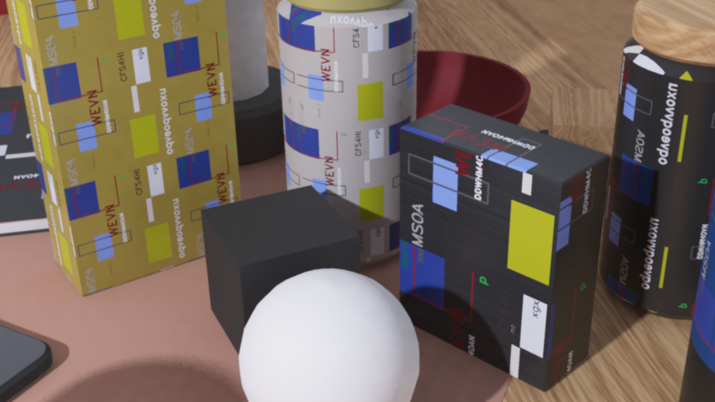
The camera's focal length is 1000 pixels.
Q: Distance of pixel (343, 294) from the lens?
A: 35.1 cm
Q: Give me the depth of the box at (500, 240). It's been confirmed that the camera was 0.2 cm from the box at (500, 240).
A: 0.2 cm can't be right. It looks like about 39 cm.
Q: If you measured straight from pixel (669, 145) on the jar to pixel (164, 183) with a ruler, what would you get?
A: 22.8 cm
